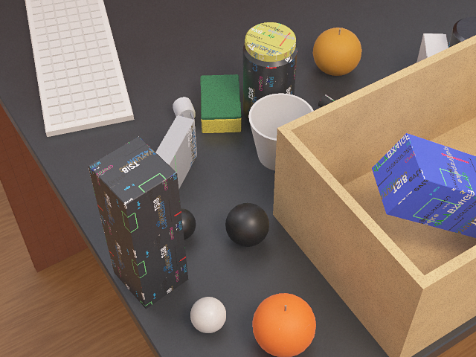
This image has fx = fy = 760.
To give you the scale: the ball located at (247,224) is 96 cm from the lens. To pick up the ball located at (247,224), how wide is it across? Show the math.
Distance = 96.0 cm, as given
Endpoints: (225, 224), (268, 224)
Span in the image = 268 − 225 = 43 px
Physical span = distance × span in the image / focal length = 96.0 × 43 / 760 = 5.4 cm
